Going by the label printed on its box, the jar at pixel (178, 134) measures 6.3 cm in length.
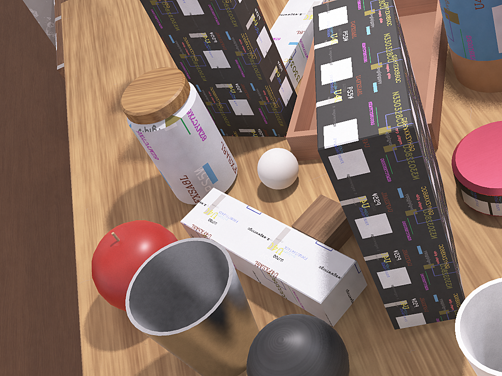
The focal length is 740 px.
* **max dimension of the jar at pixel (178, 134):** 6.3 cm.
